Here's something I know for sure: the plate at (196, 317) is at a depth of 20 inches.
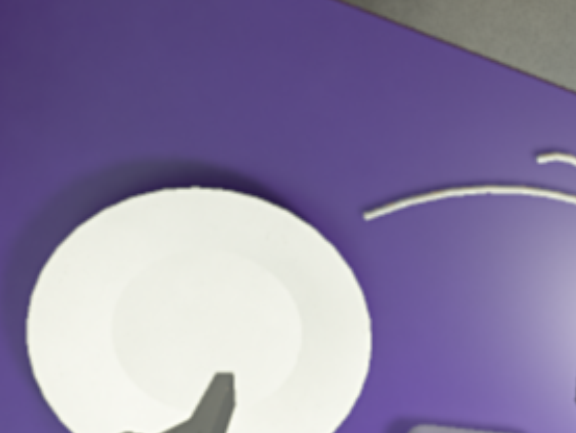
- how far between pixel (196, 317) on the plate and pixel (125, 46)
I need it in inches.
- 8.5 inches
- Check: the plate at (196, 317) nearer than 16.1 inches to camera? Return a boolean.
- false
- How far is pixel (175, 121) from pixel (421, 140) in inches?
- 7.2 inches
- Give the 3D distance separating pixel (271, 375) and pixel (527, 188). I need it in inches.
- 10.3 inches
